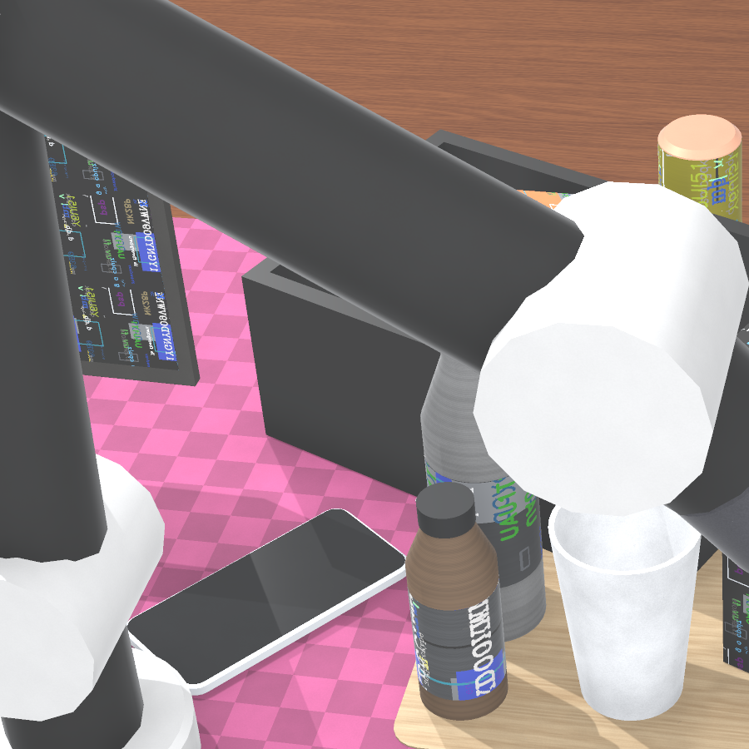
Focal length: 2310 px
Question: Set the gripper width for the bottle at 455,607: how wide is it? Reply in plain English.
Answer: 4.7 centimeters or so.

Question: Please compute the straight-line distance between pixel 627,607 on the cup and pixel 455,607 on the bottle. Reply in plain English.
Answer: ~9 centimeters

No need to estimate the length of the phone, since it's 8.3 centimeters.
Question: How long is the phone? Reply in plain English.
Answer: You said it's 8.3 centimeters.

